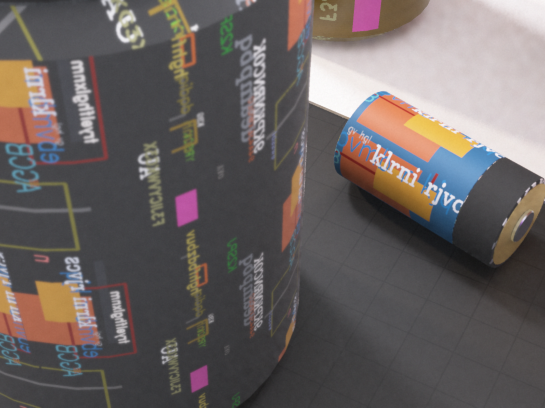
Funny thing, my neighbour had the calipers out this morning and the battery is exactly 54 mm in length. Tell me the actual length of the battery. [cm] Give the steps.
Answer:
Real span = 5.4 cm (from the question)
There's nothing to calculate: the length is 5.4 cm.
